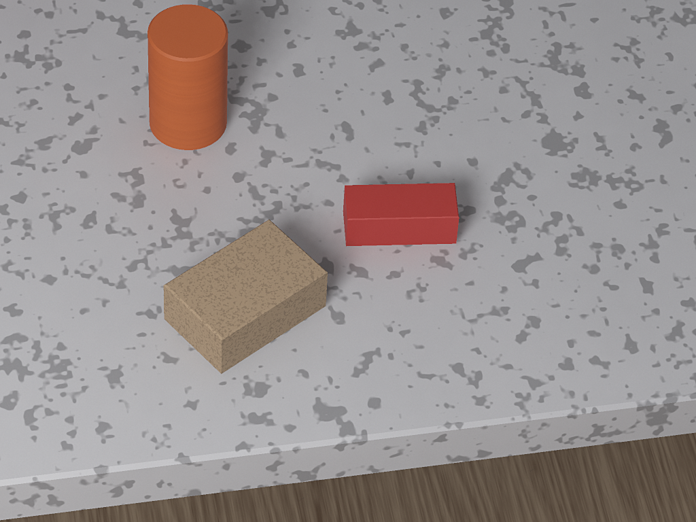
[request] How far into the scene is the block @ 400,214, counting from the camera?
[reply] 1.3 meters
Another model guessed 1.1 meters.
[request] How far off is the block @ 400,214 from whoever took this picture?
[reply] 1.3 meters
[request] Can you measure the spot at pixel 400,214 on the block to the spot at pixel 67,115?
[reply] 0.2 meters
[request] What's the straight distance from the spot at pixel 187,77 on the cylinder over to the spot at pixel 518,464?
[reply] 0.8 meters
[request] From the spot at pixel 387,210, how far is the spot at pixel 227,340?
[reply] 0.1 meters
